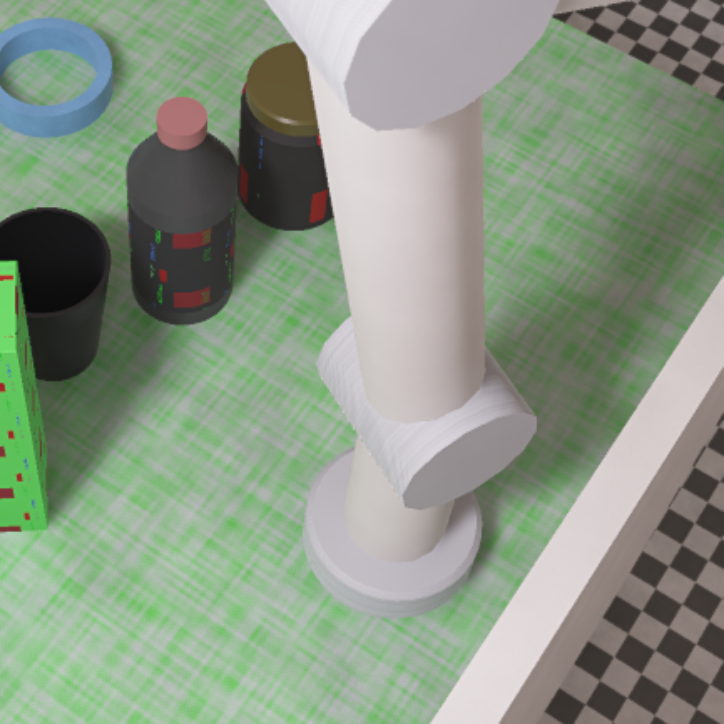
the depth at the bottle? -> about 96 cm
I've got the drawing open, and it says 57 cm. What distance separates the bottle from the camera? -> 57 cm
